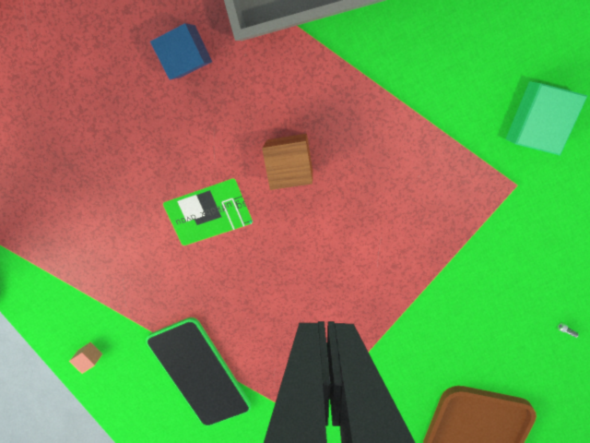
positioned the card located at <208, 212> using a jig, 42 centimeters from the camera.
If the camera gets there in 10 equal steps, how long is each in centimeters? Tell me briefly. That would be 4.2 centimeters.
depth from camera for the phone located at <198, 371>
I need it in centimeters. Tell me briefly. Along the camera's viewing axis, the phone located at <198, 371> is 47.5 centimeters out.
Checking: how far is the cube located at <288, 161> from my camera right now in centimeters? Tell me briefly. Measured from the camera, the cube located at <288, 161> is 36.5 centimeters away.
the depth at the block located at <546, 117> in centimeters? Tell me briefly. The camera is separated from the block located at <546, 117> by 35.7 centimeters.
